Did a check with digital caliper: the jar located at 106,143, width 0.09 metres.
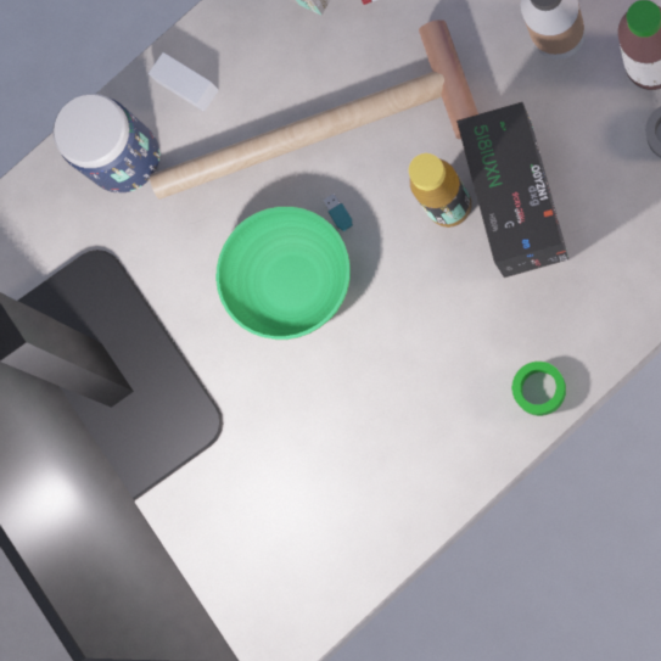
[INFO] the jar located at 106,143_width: 0.09 metres
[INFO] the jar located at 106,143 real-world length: 0.14 metres
